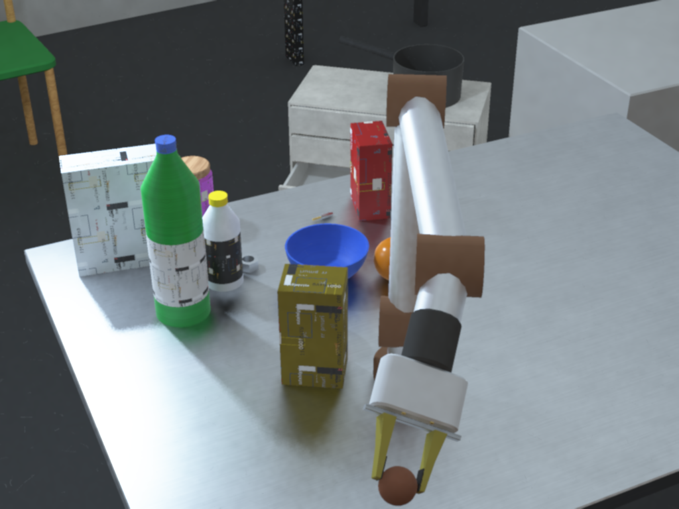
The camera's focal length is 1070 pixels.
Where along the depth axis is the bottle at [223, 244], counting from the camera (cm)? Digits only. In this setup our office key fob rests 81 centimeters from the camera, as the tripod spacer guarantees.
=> 173.6
